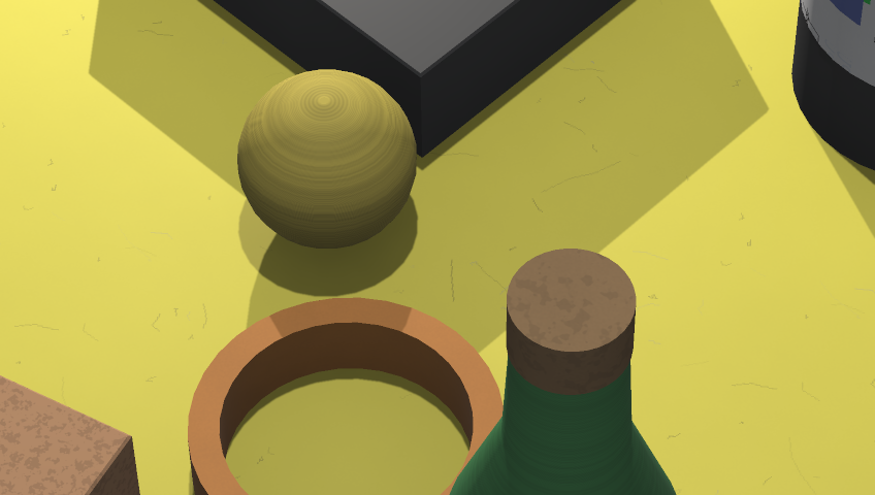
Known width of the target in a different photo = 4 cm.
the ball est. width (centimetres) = 6
